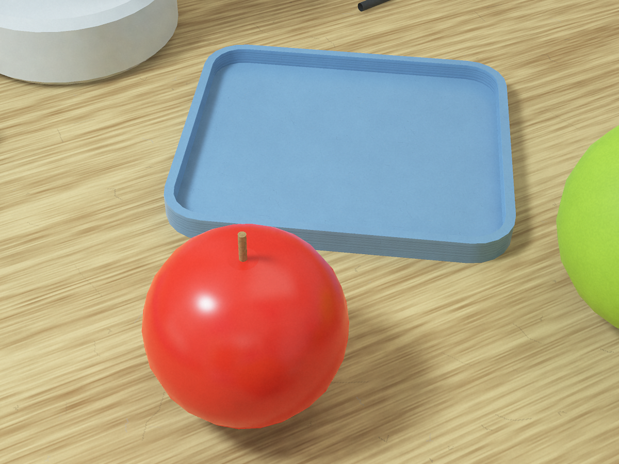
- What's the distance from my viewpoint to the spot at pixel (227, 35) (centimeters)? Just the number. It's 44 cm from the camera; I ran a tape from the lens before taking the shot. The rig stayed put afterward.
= 44
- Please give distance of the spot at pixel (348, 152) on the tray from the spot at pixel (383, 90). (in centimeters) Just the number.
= 4.5
